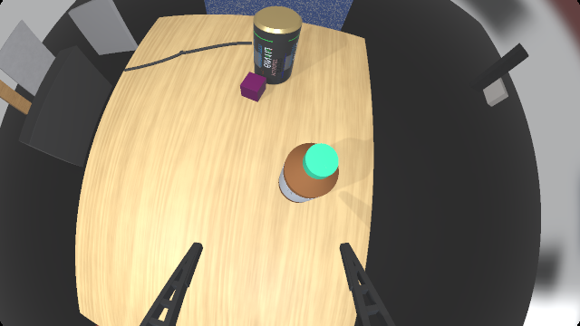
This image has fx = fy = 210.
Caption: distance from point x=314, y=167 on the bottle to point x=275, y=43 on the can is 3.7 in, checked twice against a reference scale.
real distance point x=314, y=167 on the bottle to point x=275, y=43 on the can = 3.7 in
